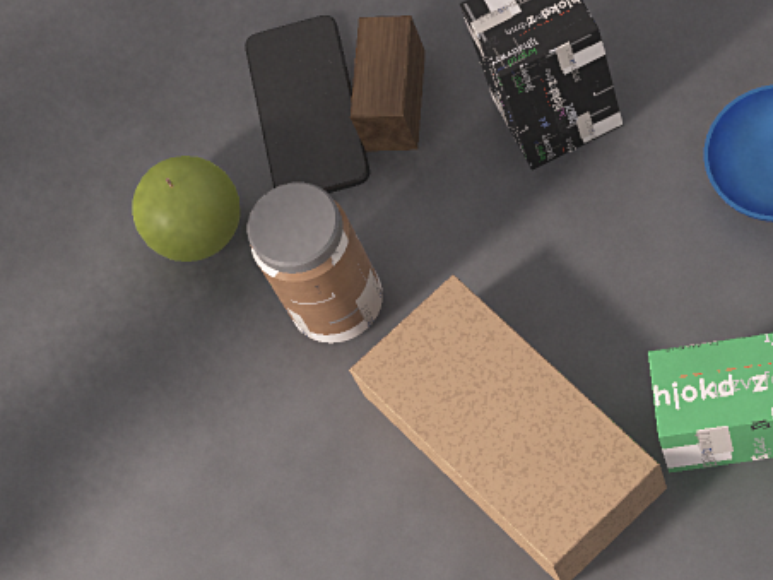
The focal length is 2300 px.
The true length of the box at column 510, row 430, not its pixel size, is 0.21 m.
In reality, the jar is 0.07 m wide.
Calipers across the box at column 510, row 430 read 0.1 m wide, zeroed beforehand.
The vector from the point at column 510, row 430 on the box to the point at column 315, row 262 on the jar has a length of 0.17 m.
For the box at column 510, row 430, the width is 0.1 m.
